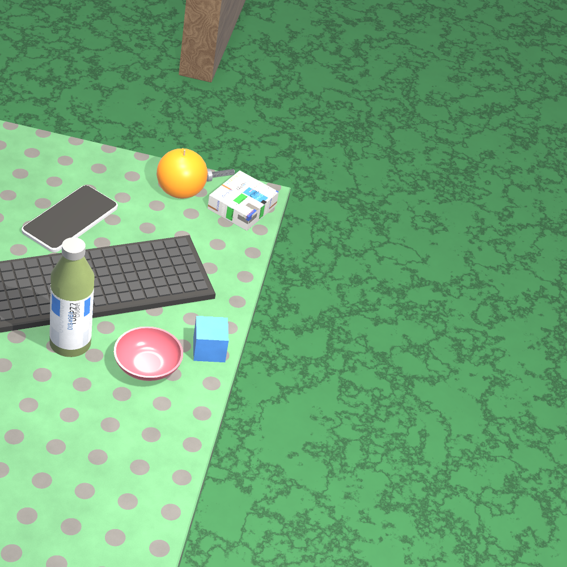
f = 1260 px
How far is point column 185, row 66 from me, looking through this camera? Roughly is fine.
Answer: 12 ft
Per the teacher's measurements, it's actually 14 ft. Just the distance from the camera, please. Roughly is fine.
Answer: 14 ft
